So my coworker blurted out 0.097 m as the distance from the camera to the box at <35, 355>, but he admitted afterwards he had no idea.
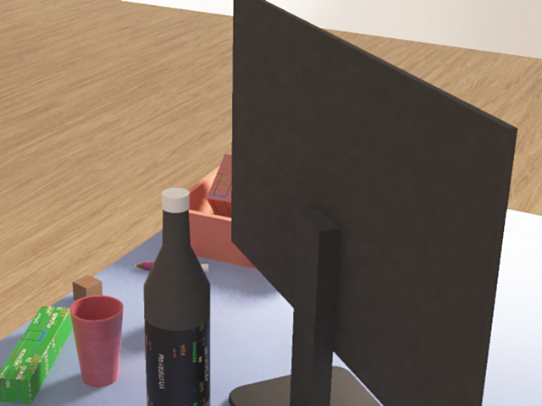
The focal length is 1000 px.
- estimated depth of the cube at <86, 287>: 1.454 m
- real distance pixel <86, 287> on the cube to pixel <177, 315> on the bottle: 0.381 m
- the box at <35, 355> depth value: 1.273 m
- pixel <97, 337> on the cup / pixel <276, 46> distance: 0.419 m
